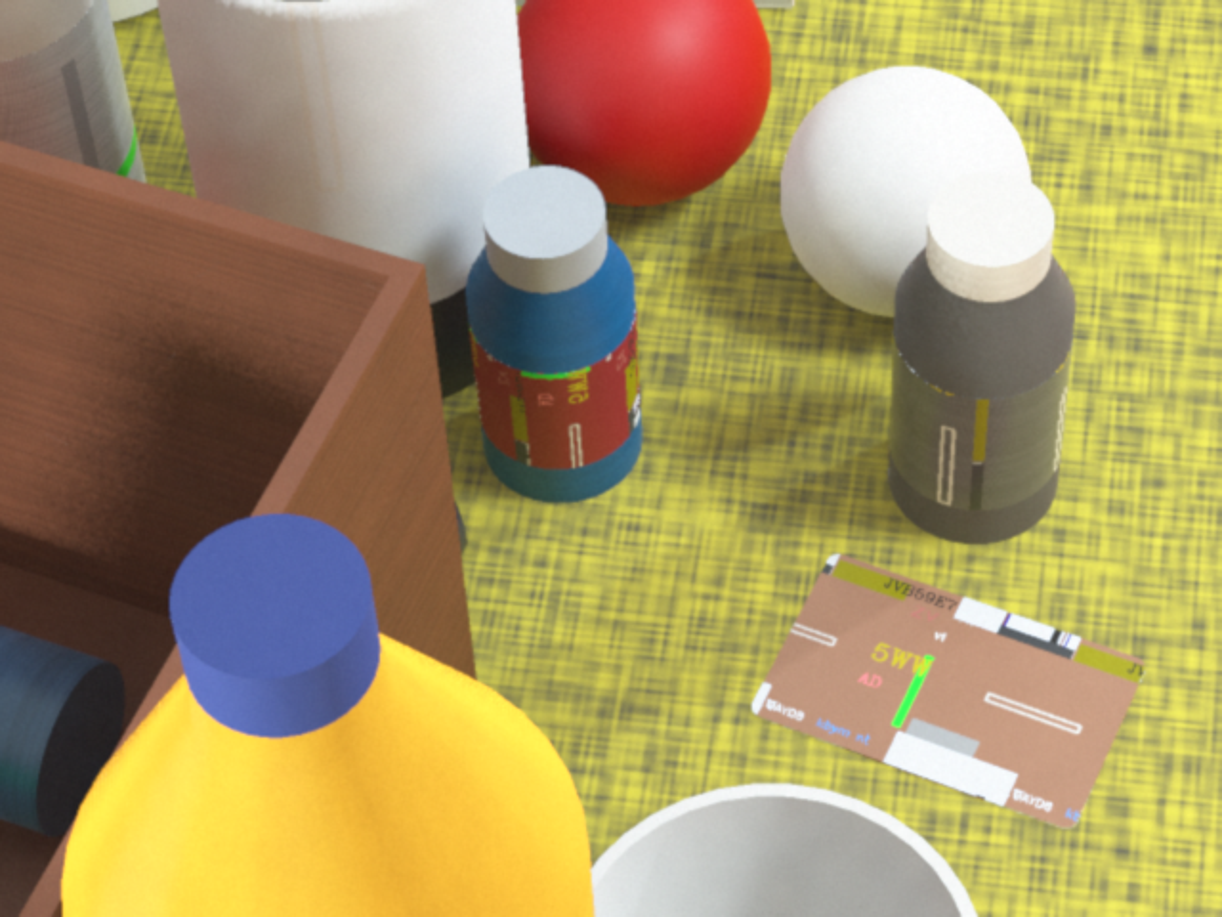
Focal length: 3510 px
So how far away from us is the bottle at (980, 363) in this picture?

The bottle at (980, 363) sits about 85 cm away.

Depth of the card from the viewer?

That's 88 cm.

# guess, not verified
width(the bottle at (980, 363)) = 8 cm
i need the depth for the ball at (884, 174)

Depth: 90 cm.

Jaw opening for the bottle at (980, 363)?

Around 4 cm, I'd say.

